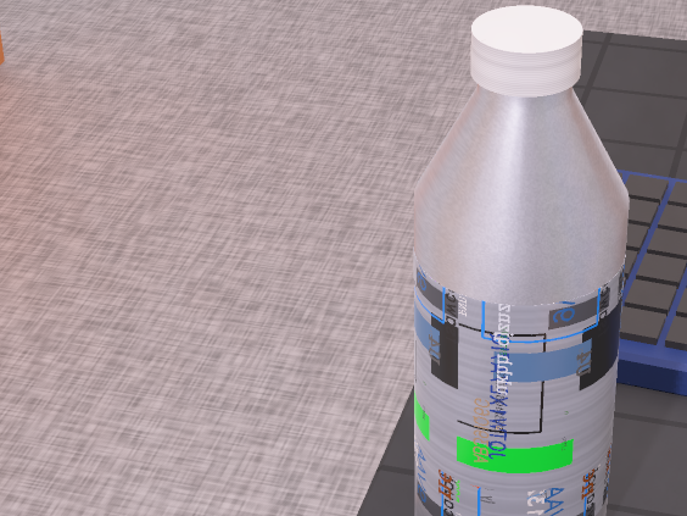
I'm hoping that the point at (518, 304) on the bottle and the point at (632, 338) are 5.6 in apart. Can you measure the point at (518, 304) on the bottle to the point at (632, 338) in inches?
~5.8 in

